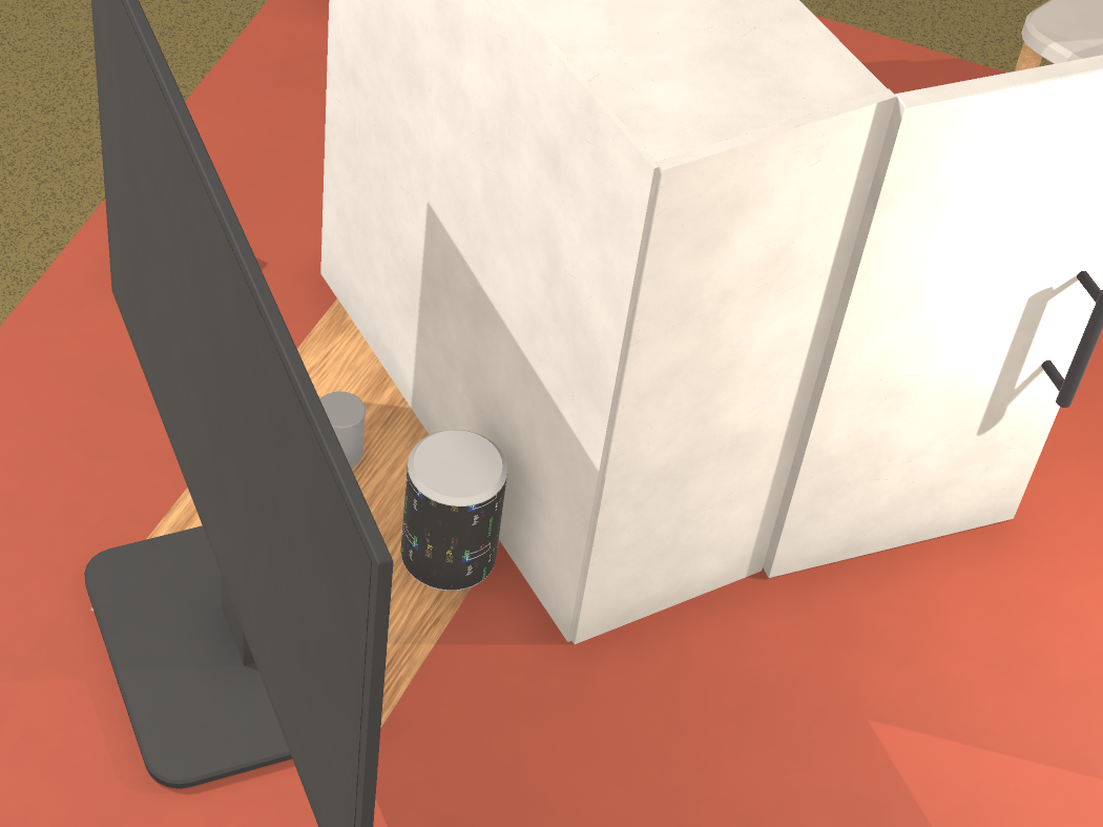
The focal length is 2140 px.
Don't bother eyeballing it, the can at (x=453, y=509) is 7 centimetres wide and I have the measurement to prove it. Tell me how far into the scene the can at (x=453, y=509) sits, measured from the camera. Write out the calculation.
Physical span: about 7.0 cm (from the question)
Edges: (404, 504), (501, 516)
Span in the image = sqrt((501 - 404)^2 + (516 - 504)^2) = 98 px
Depth = focal length * physical span / span in the image = 2140 * 7.0 / 98 = 152.9 cm
